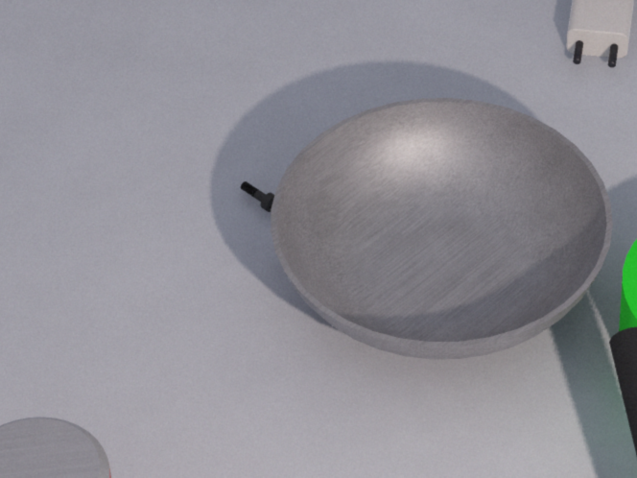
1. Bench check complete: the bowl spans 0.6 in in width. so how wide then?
About 0.6 ft, going by the photo. Is 0.6 in a typo?
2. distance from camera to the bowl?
~4.9 ft
